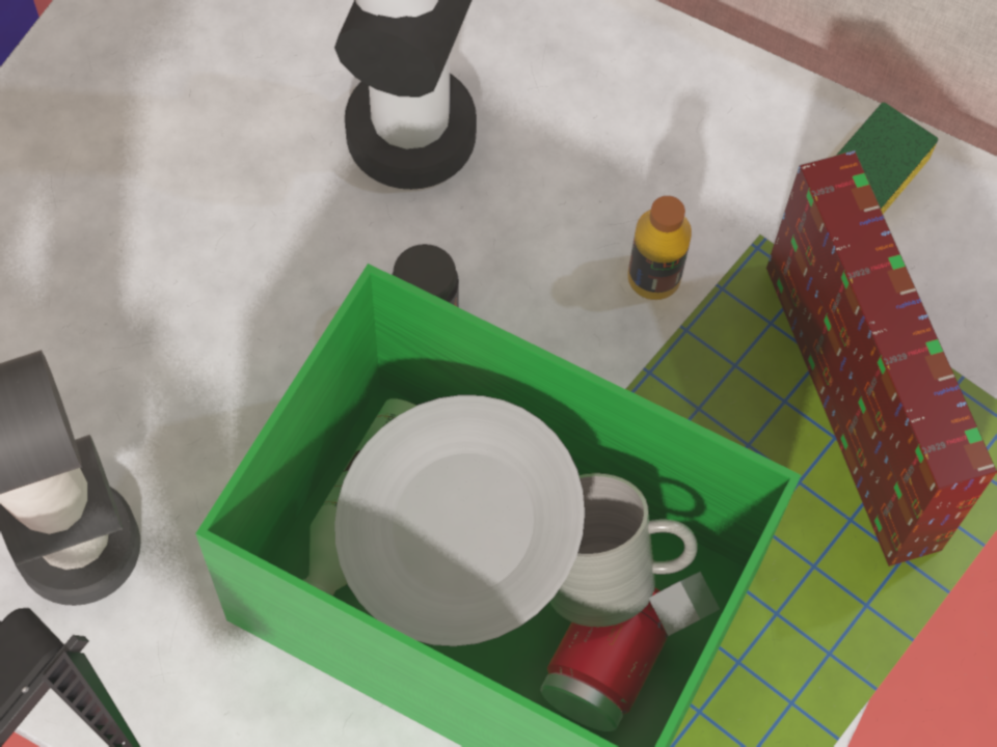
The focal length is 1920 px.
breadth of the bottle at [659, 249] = 0.05 m
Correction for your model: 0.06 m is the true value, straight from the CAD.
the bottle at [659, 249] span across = 0.06 m
